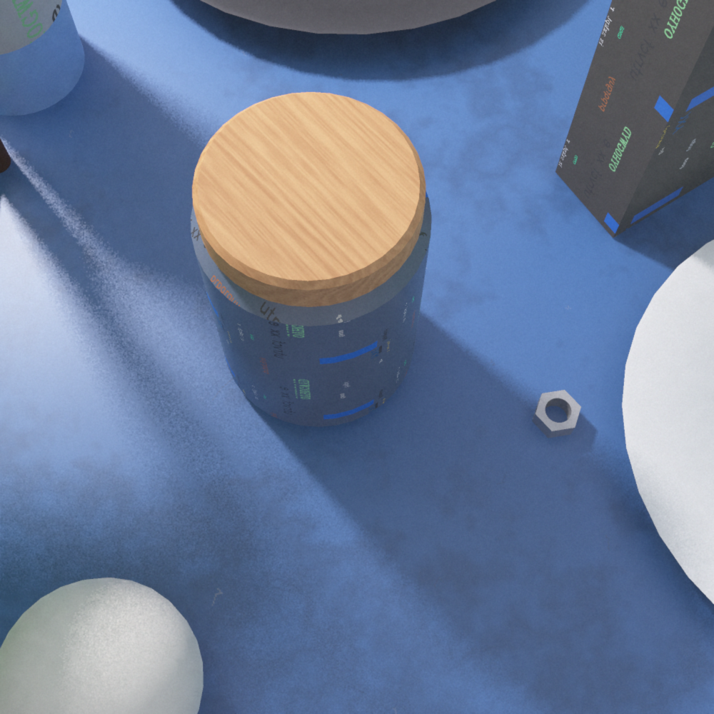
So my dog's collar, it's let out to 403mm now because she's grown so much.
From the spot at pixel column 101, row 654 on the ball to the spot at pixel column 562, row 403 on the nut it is 199mm.
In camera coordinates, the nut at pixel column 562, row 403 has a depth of 394mm.
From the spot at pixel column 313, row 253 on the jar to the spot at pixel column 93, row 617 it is 130mm.
